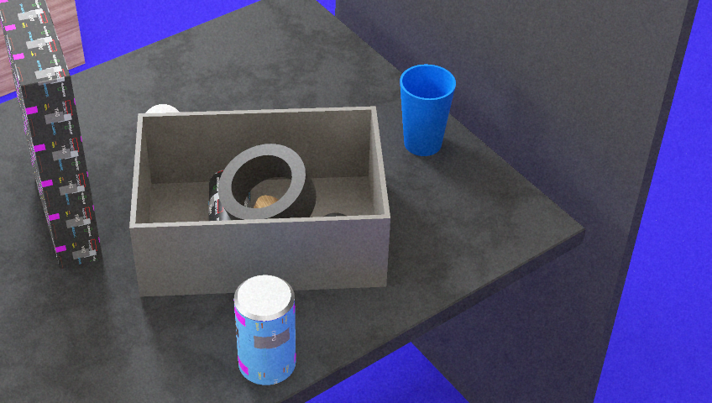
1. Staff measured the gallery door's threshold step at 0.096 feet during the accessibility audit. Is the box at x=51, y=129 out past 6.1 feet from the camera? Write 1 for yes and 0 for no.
0
